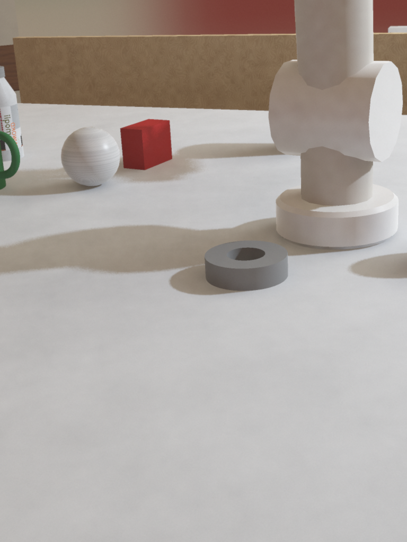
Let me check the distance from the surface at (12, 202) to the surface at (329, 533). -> It comes to 66.4 cm.
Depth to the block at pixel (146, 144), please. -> Close to 106.5 cm.
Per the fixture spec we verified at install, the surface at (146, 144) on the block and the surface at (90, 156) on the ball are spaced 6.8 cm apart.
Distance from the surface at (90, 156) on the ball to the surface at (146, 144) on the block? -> That's given as 6.8 cm.
